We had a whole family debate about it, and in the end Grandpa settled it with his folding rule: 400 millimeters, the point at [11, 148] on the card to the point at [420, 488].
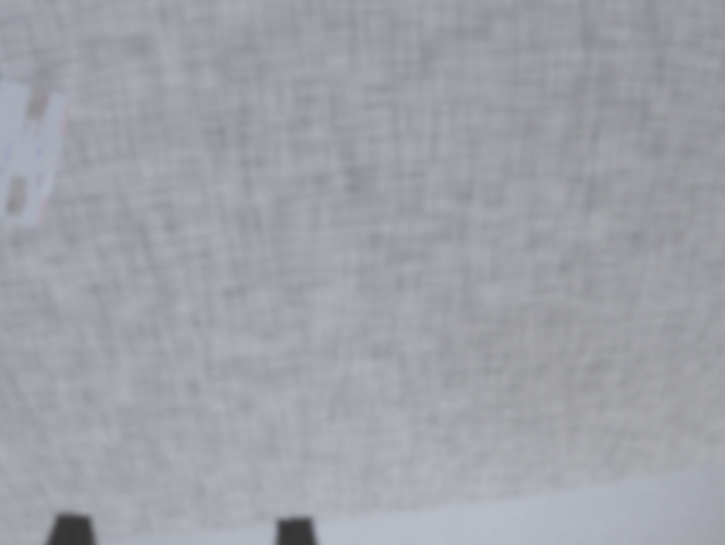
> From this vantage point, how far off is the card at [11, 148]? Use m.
about 0.352 m
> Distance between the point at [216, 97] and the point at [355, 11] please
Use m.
about 0.086 m
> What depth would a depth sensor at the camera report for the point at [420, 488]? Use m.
about 0.558 m
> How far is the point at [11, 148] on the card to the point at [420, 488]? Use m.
0.4 m
